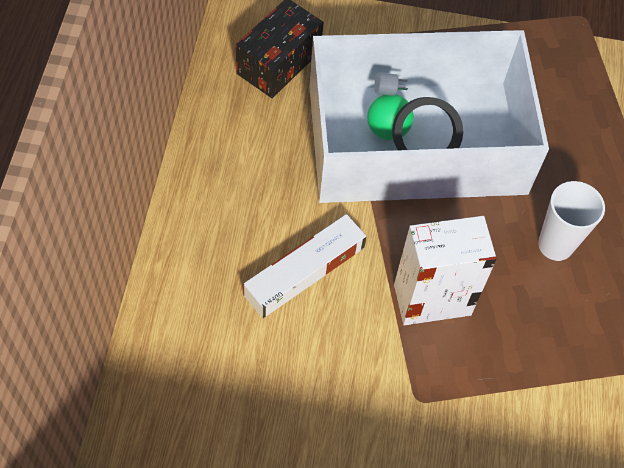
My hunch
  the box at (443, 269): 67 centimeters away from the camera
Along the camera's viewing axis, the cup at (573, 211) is 140.7 centimeters out.
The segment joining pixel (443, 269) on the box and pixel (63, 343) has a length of 44.9 centimeters.
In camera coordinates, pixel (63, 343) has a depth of 111.6 centimeters.
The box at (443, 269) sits 123.9 centimeters from the camera.
